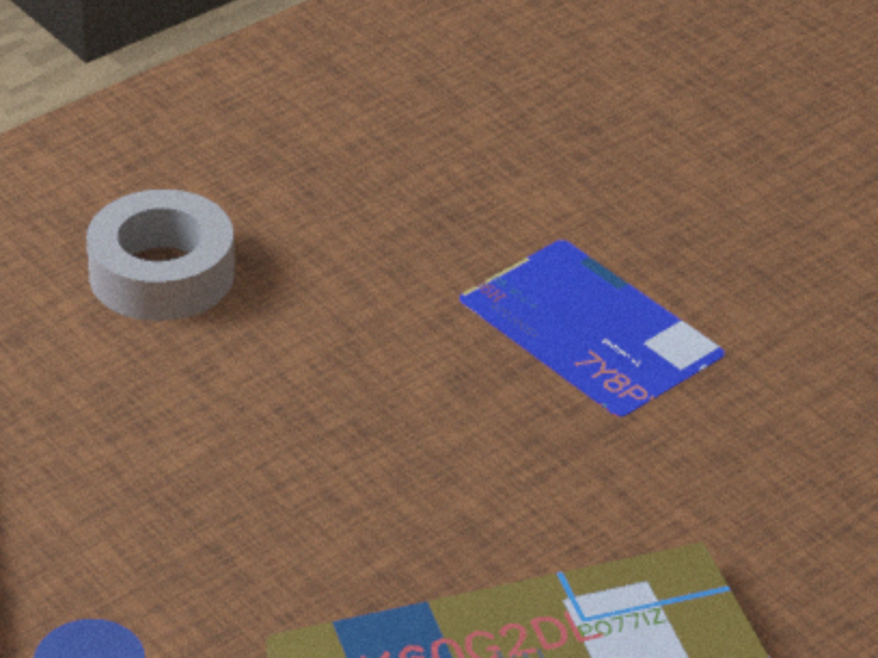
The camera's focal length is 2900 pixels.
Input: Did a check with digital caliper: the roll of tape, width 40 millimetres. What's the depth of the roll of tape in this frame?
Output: 805 millimetres
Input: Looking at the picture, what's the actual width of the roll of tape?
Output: 40 millimetres
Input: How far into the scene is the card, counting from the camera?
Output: 804 millimetres
